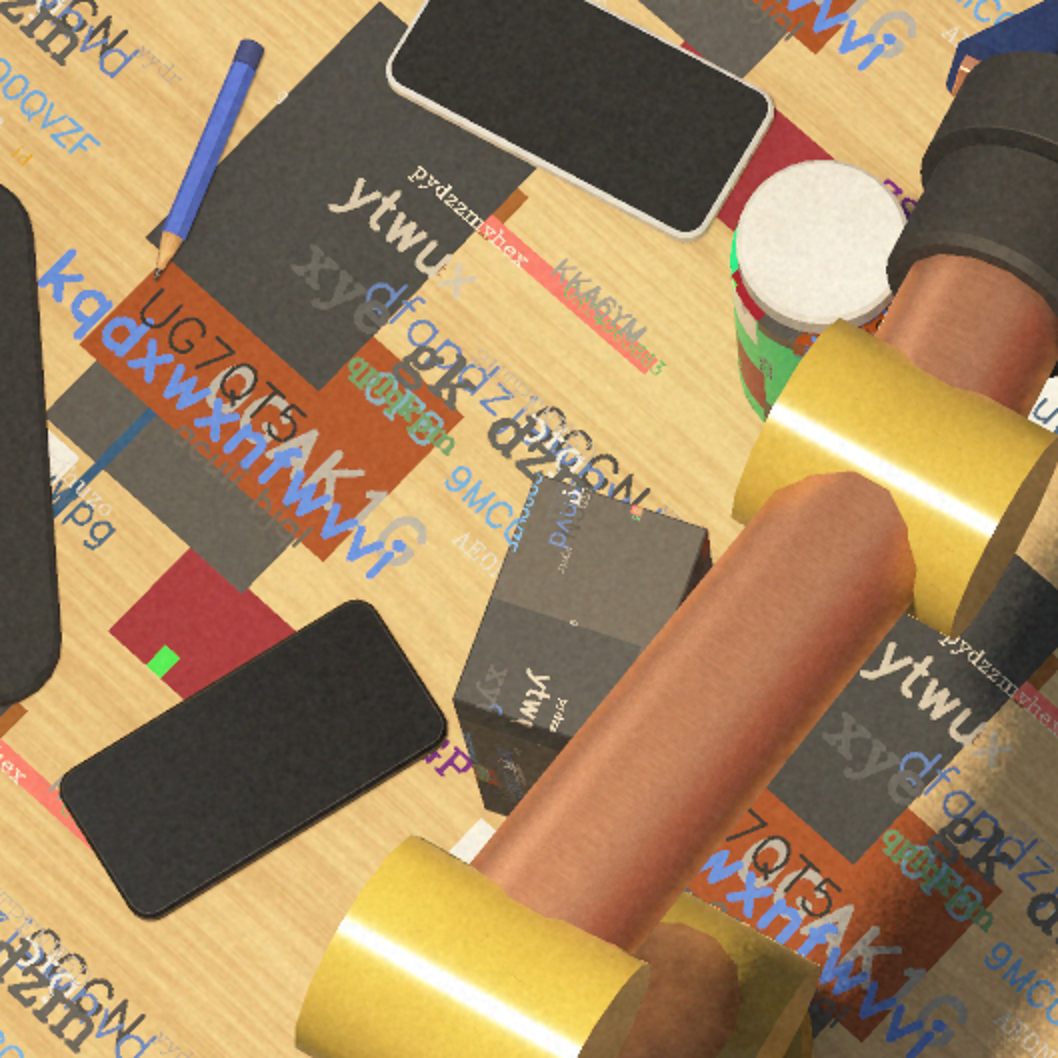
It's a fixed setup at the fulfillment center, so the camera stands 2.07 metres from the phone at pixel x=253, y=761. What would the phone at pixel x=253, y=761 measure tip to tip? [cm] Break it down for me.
Distance from the camera ≈ 207.0 cm, as given
Endpoints: (97, 855), (411, 663)
Apparent size = sqrt((411 - 97)^2 + (855 - 663)^2) = 368 px
Focal length ≈ 5270 px
Real size = distance from the camera * apparent size / focal length = 207.0 * 368 / 5270 = 14.5 cm
